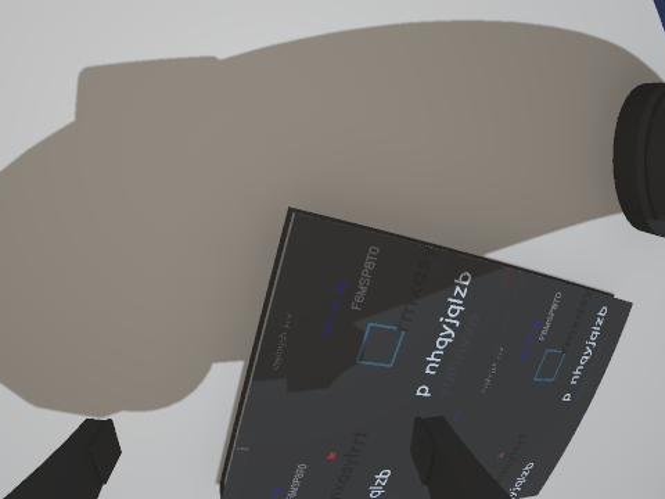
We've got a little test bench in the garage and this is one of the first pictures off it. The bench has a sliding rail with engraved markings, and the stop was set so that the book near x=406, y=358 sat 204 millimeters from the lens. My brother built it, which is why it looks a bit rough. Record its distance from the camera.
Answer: The camera is 204 millimeters from the book near x=406, y=358.
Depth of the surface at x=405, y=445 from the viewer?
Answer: Depth: 219 millimeters.
